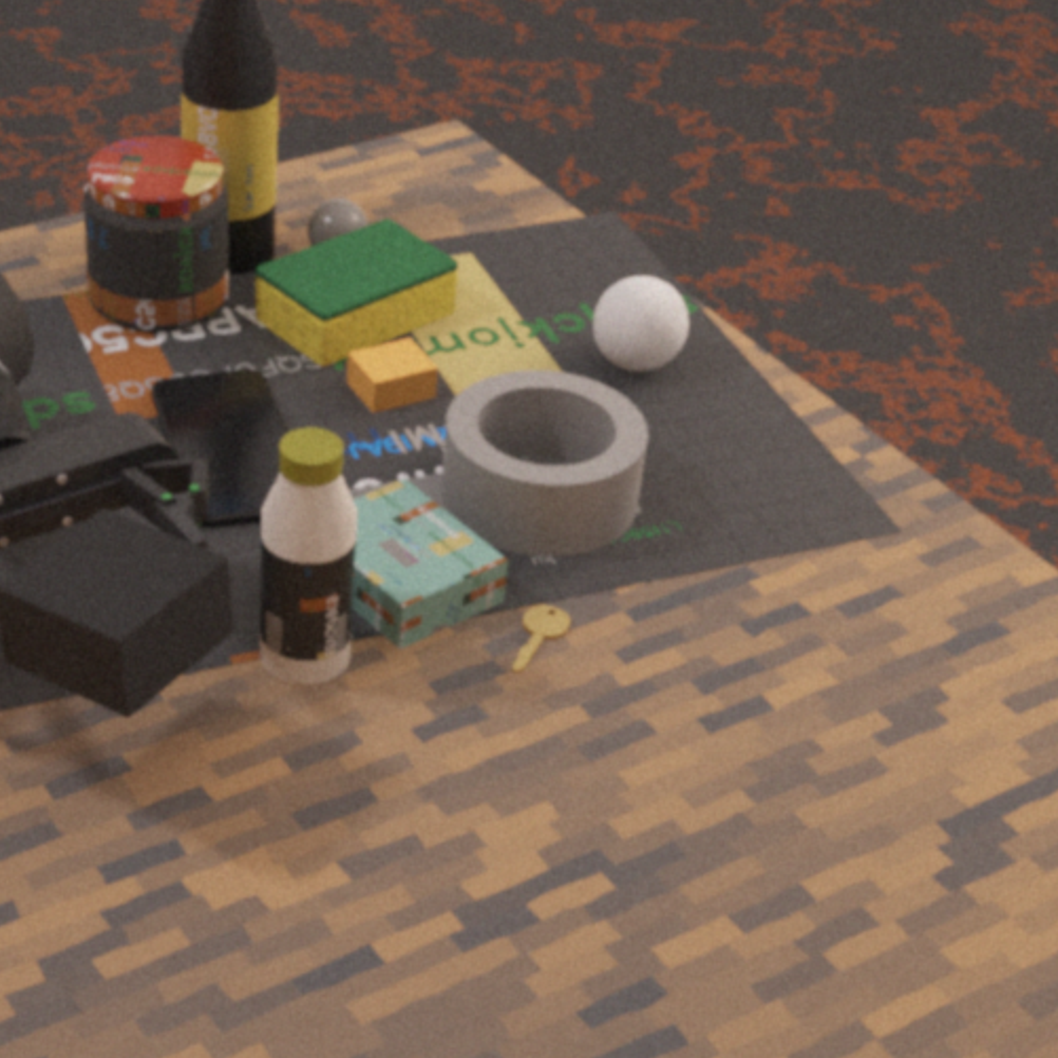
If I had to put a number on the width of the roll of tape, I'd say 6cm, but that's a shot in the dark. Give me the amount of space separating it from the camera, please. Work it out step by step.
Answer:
True size ≈ 10.4 cm
Edges: (445, 453), (640, 473)
Size in the image = sqrt((640 - 445)^2 + (473 - 453)^2) = 196 px
Focal length ≈ 2130 px
Depth = focal length * true size / size in the image = 2130 * 10.4 / 196 = 113.0 cm
